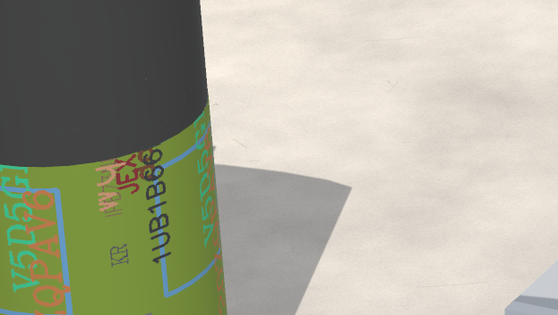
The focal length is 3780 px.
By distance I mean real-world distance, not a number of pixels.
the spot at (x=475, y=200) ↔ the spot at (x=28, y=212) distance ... 32.7 centimetres
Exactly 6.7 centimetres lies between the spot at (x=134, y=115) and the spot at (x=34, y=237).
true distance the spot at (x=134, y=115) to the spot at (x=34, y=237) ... 6.7 centimetres
